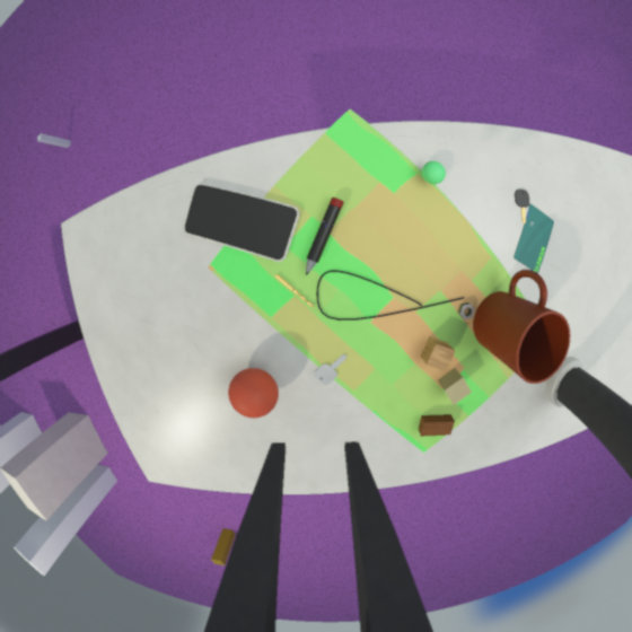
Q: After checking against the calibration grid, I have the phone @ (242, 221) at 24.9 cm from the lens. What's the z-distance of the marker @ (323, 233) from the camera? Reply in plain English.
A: The camera is separated from the marker @ (323, 233) by 24.1 cm.
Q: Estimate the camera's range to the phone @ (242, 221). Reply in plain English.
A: The scene depth at the phone @ (242, 221) is 24.9 cm.
